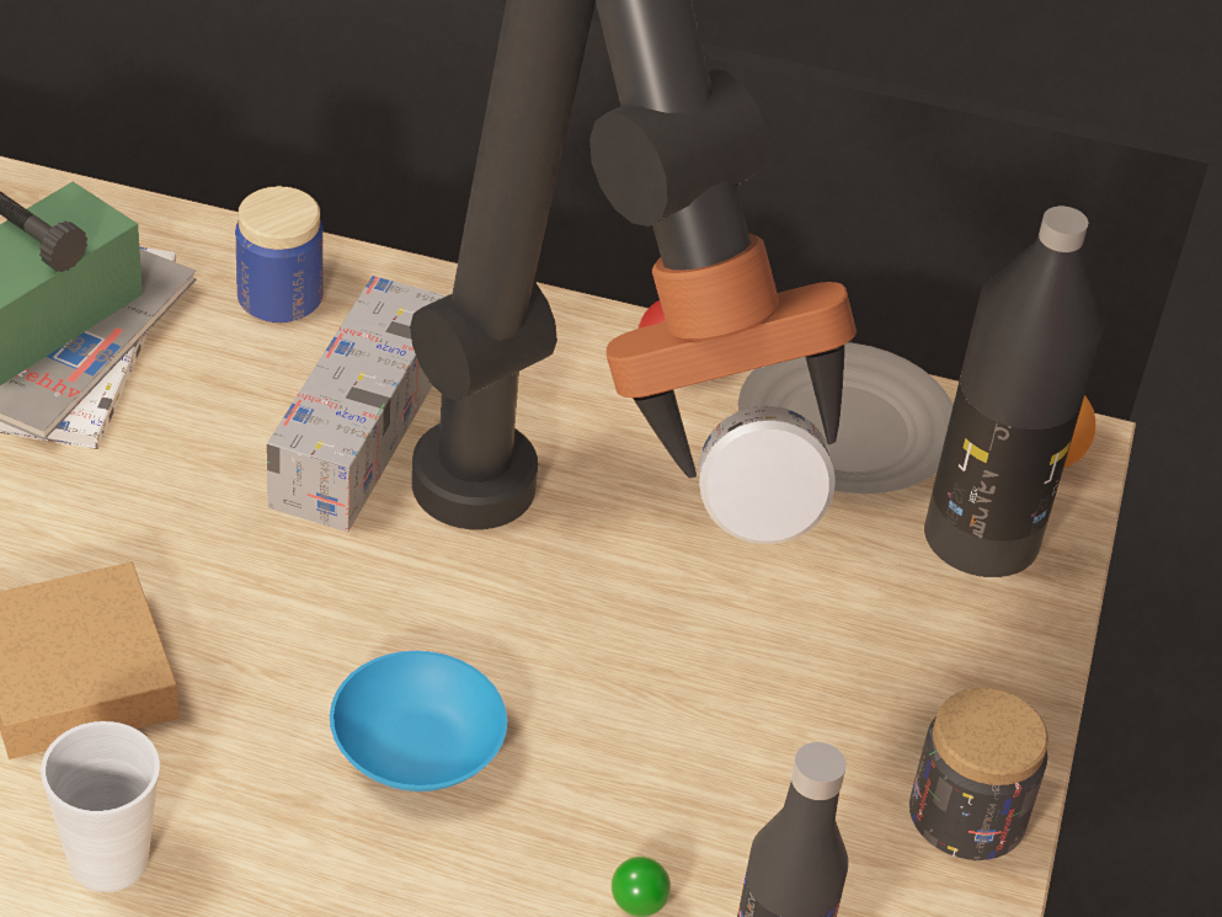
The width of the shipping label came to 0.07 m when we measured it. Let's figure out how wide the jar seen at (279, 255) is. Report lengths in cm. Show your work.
Depth ≈ 207.8 cm
Edges: (236, 254), (323, 254)
Size in pixels = 323 - 236 = 87 px
Focal length ≈ 2560 px
True size = depth × size in pixels / focal length = 207.8 × 87 / 2560 = 7.1 cm
